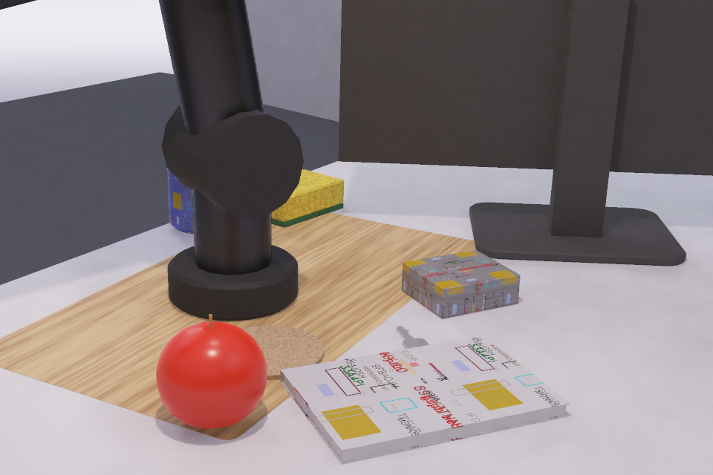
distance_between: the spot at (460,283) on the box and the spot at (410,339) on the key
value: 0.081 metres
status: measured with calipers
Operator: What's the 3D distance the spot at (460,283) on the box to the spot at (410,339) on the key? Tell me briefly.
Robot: Straight line: 0.081 metres.
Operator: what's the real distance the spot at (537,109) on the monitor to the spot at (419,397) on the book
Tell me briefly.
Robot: Straight line: 0.441 metres.
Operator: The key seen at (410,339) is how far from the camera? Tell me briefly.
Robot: 0.83 metres.
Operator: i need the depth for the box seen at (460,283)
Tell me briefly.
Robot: 0.878 metres from the camera.
